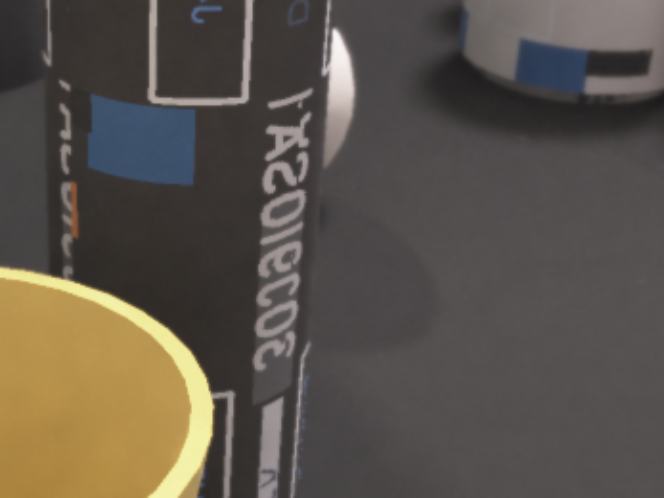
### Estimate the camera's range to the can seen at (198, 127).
approximately 24.9 cm

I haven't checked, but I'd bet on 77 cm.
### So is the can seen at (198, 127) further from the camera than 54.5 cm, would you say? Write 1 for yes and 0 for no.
0

